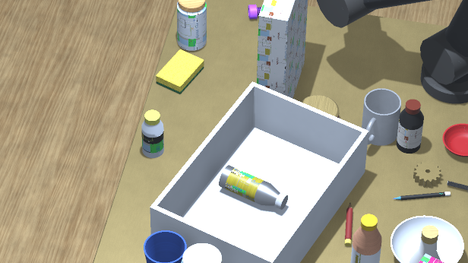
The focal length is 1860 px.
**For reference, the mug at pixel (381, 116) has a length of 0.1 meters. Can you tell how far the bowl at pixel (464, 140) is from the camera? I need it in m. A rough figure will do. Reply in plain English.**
The depth at the bowl at pixel (464, 140) is 3.3 meters.

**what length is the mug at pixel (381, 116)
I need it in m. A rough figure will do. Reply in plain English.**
The overall length of the mug at pixel (381, 116) works out to 0.1 meters.

